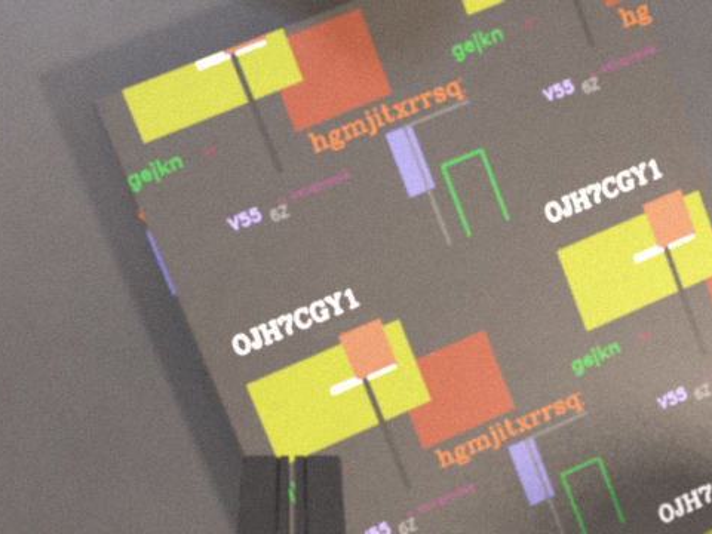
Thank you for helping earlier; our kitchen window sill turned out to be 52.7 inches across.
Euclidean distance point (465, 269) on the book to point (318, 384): 1.9 inches
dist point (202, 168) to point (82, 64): 1.6 inches
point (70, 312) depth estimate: 8.6 inches
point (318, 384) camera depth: 8.7 inches
